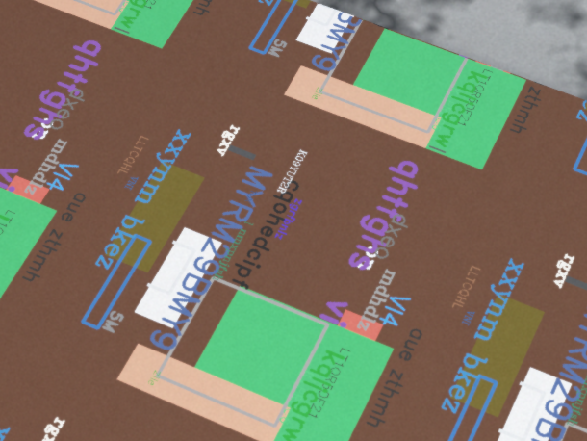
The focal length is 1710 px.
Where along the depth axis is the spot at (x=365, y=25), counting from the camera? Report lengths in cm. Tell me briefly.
Maybe 31.6 centimeters.
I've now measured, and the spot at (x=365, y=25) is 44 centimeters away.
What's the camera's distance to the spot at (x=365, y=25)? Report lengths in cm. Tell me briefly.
Depth: 44 centimeters.
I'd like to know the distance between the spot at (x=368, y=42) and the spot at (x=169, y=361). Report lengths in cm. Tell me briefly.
10.3 centimeters
